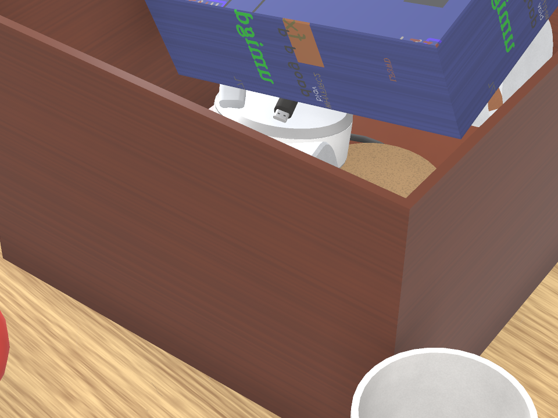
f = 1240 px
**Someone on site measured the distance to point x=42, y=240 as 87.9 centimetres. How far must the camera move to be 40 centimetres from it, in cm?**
47.9 centimetres.

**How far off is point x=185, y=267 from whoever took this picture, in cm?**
78.9 centimetres.

